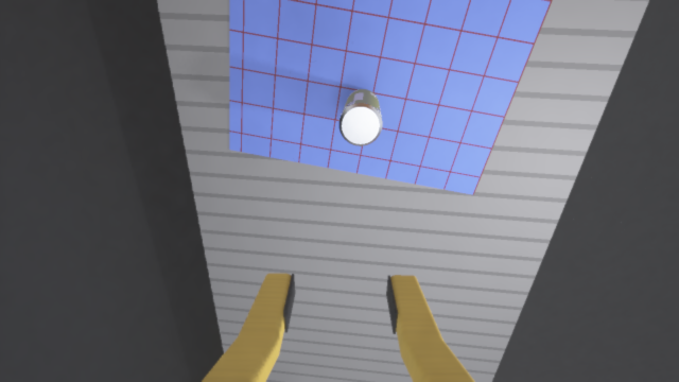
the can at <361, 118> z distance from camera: 36.3 cm
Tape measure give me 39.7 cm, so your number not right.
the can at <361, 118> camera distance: 39.7 cm
